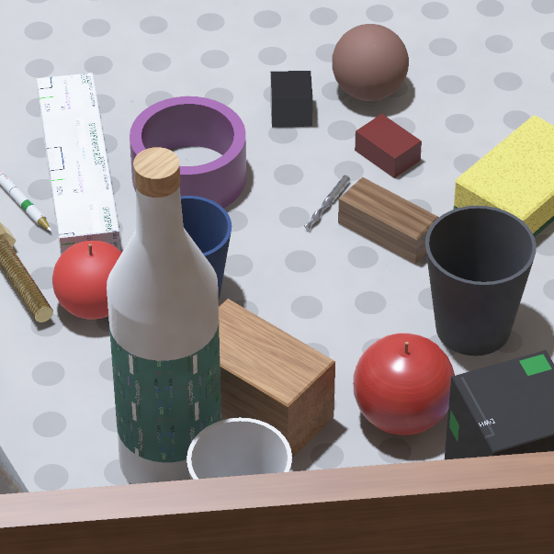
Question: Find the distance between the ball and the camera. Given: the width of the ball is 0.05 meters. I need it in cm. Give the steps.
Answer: Physical size: about 5.0 cm (as stated)
Edges: (332, 62), (408, 62)
Size in pixels = 408 - 332 = 76 px
Focal length: about 2310 px
Depth = focal length * physical size / size in pixels = 2310 * 5.0 / 76 = 152.0 cm
